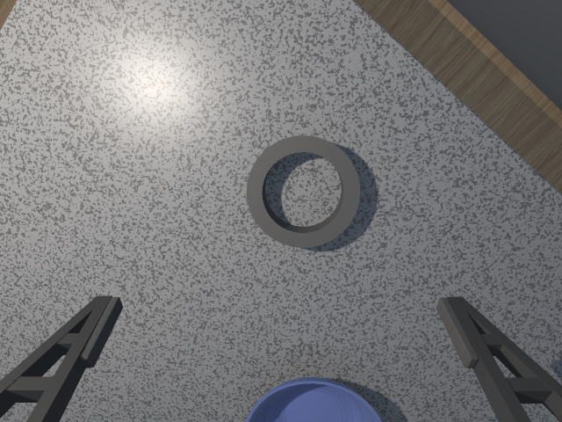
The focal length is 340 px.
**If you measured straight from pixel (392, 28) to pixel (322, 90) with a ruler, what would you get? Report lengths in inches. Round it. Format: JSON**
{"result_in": 27}

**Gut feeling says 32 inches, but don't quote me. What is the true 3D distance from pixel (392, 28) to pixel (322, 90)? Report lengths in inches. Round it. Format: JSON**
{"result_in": 27}

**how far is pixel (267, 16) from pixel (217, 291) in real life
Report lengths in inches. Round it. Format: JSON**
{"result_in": 11}

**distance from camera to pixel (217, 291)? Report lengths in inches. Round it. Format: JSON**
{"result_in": 15}

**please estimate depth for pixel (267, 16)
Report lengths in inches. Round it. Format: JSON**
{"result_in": 12}

